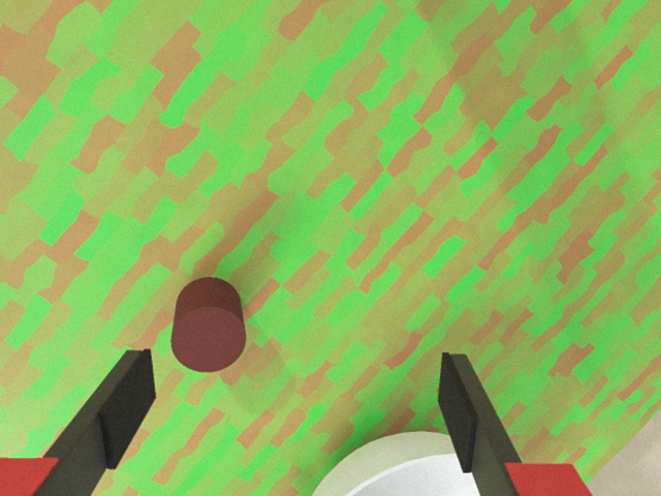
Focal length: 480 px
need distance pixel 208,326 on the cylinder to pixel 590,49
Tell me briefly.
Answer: Roughly 10 inches.
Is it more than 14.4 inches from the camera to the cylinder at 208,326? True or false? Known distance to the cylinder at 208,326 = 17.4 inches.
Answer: True.
